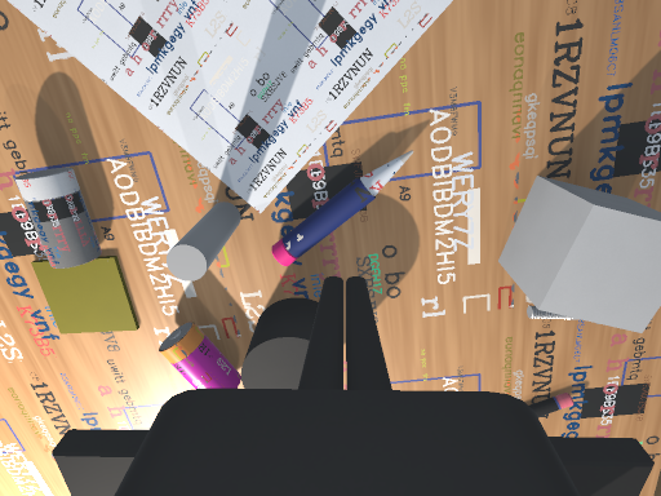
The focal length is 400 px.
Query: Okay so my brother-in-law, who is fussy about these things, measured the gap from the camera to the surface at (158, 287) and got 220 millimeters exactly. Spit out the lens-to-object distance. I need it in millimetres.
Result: 220 millimeters
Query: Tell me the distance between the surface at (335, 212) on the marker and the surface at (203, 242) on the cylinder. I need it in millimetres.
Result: around 62 millimeters
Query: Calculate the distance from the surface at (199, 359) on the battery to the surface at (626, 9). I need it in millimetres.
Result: around 253 millimeters
